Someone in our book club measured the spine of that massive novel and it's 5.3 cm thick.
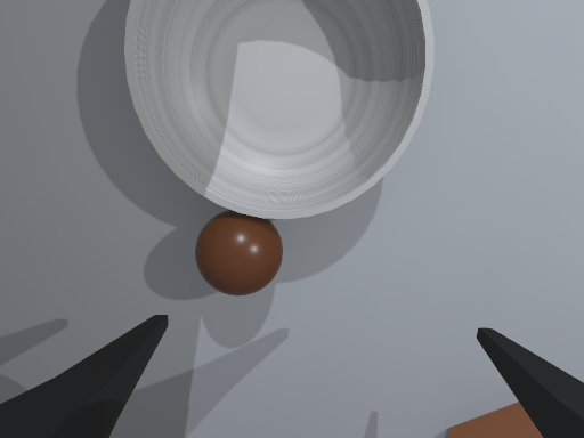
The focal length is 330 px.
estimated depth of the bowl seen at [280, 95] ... 14.7 cm
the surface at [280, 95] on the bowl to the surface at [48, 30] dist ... 10.3 cm
